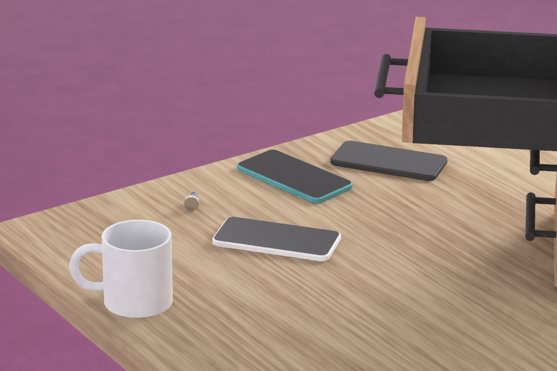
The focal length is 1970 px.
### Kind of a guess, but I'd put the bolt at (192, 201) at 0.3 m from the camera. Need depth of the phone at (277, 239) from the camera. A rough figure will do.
about 2.3 m

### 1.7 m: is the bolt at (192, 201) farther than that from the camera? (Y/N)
Y

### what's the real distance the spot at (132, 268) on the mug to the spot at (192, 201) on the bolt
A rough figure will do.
about 0.3 m

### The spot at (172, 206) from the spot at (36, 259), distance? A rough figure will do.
about 0.2 m

